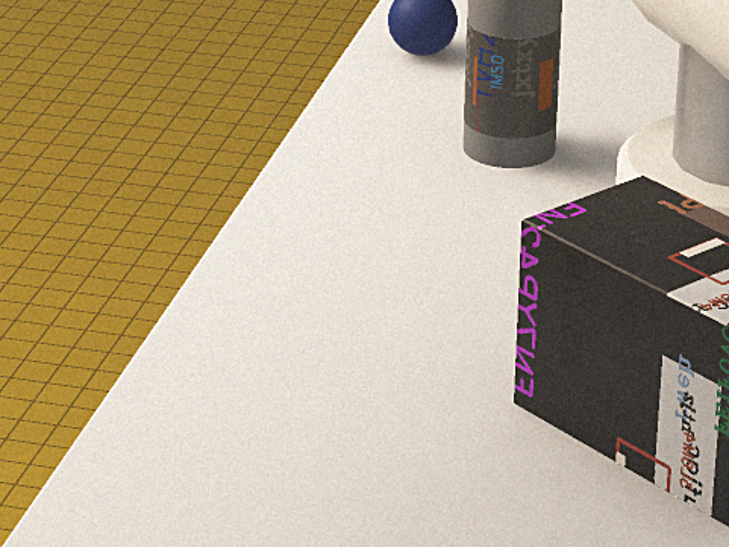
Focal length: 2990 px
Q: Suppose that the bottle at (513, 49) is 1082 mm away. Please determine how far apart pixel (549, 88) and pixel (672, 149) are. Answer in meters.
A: 0.063 m
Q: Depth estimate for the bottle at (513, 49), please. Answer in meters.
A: 1.082 m
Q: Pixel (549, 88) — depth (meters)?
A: 1.096 m
